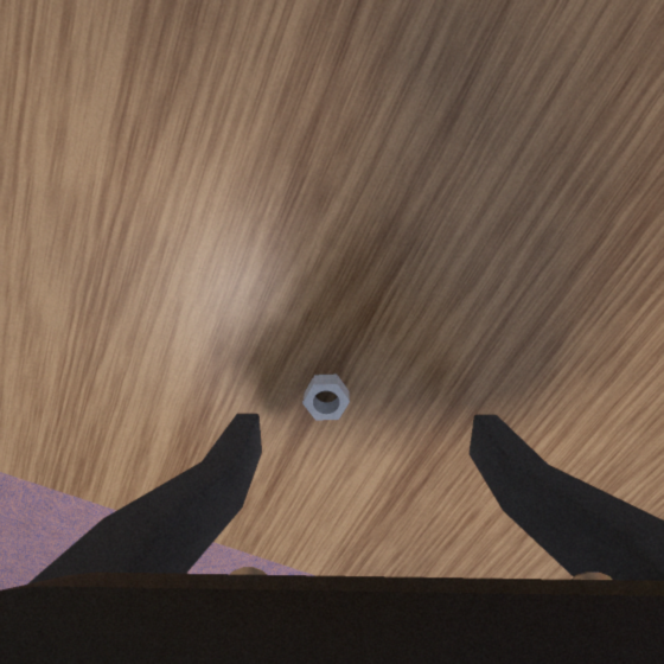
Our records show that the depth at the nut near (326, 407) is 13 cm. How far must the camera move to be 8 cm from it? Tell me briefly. That comes to 5 cm.
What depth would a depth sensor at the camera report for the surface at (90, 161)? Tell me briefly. The depth of the surface at (90, 161) is 10.3 cm.
